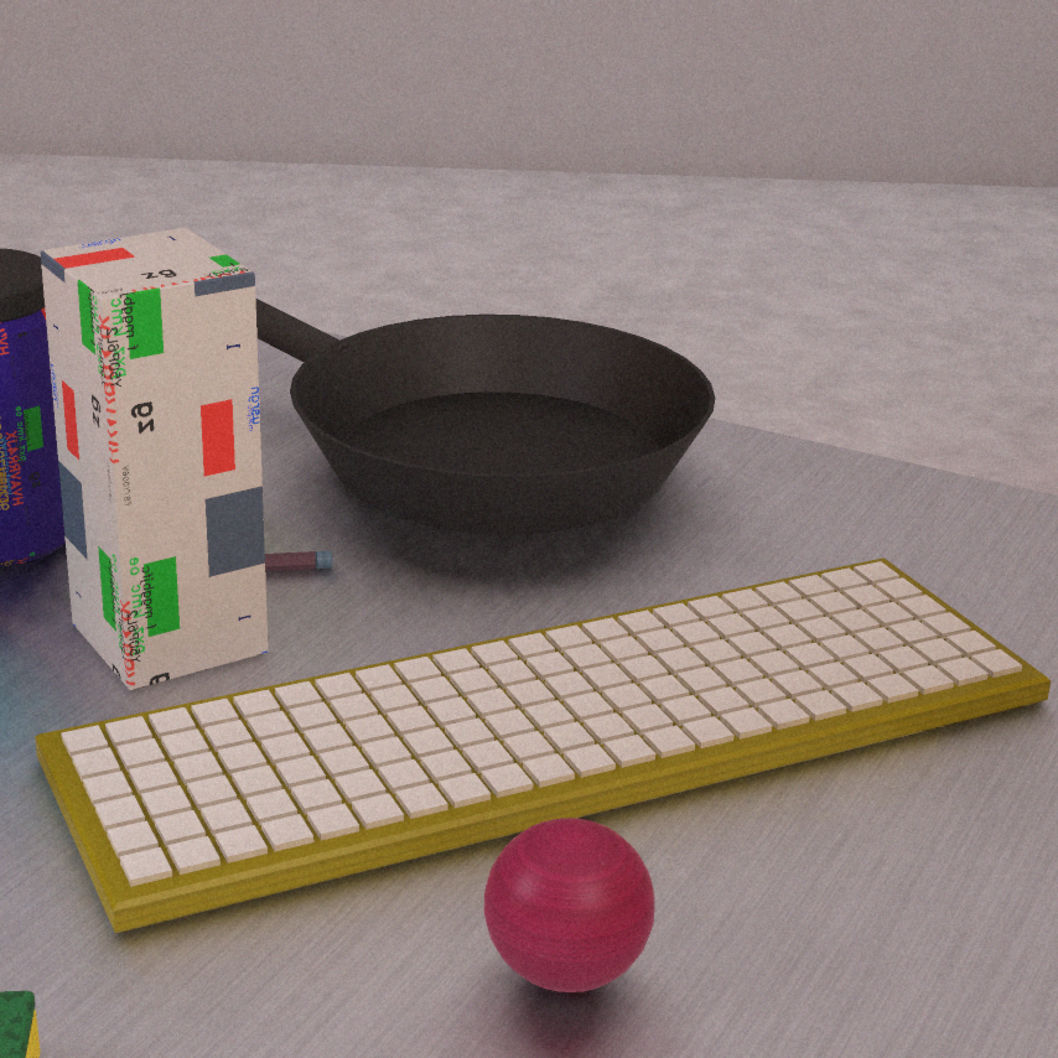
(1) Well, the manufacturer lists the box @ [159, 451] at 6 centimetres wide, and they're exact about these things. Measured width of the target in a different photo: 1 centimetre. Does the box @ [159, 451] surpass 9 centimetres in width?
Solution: no
